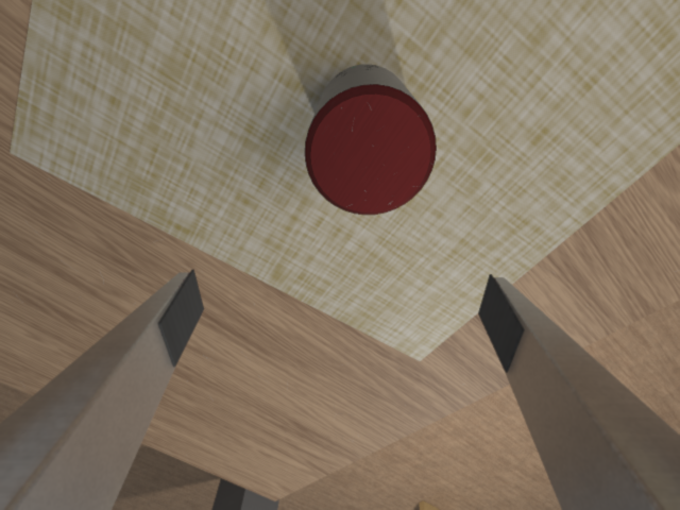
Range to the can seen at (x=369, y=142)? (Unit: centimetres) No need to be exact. 19cm.
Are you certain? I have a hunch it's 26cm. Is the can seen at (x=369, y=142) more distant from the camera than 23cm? Nope.
